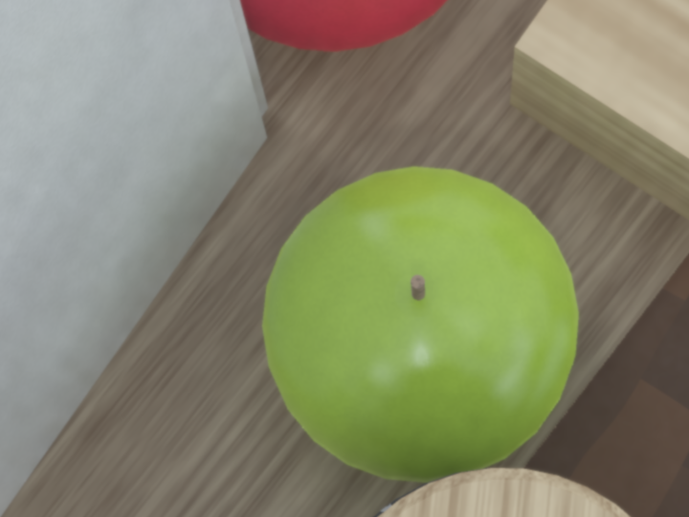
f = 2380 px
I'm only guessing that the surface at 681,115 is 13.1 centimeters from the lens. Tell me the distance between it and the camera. 45 centimeters
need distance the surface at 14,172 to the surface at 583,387 15.9 centimeters
